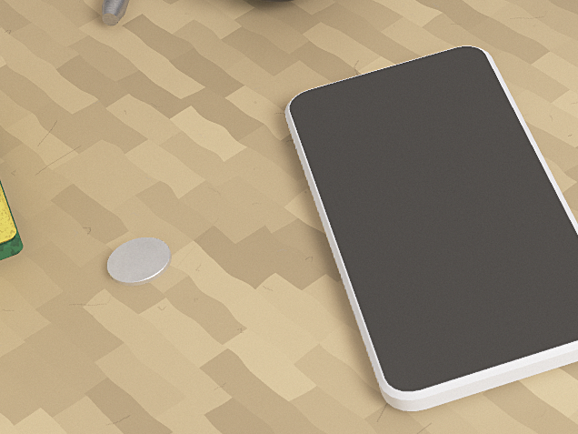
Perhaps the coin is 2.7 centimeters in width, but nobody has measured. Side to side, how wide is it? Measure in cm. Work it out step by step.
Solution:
Depth ≈ 56.7 cm
Edge pixels: (108, 271), (170, 251)
Span in the image = sqrt((170 - 108)^2 + (271 - 251)^2) = 65 px
Focal length ≈ 1710 px
Real span = depth * span in the image / focal length = 56.7 * 65 / 1710 = 2.2 cm
